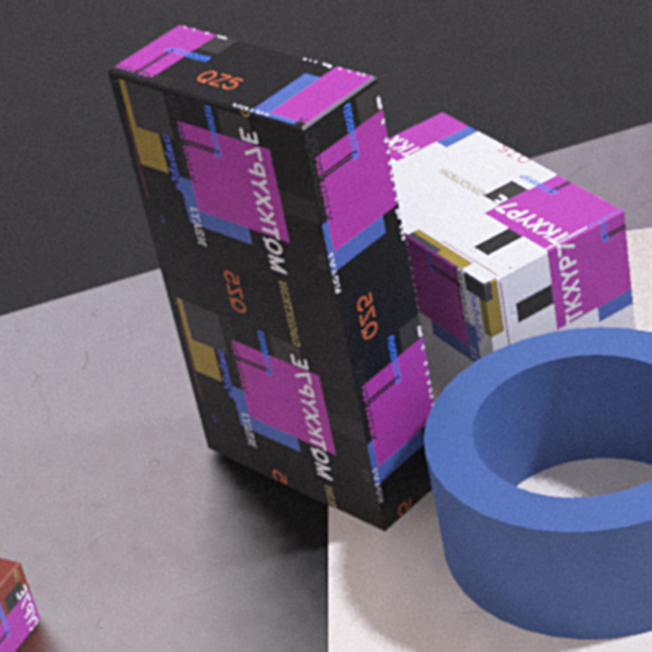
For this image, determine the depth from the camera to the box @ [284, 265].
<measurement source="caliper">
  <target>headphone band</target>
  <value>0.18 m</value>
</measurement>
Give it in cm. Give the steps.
Actual span ≈ 18.1 cm
Edges: (232, 40), (360, 519)
Span in pixels = √((360 − 232)² + (519 − 40)²) = 496 px
Focal length ≈ 1890 px
Distance from the camera = focal length × actual span / span in pixels = 1890 × 18.1 / 496 = 69.0 cm
